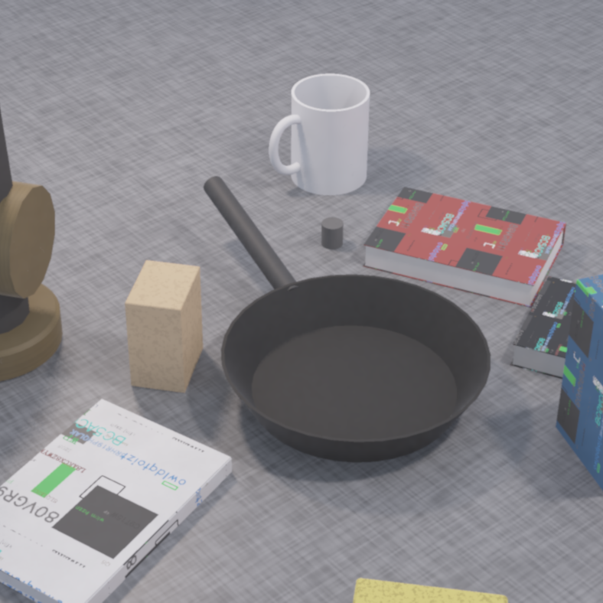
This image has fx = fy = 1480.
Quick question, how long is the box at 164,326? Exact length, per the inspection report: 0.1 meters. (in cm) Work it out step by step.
Physical size = 10.0 cm (from the question)
So the length is 10.0 cm.
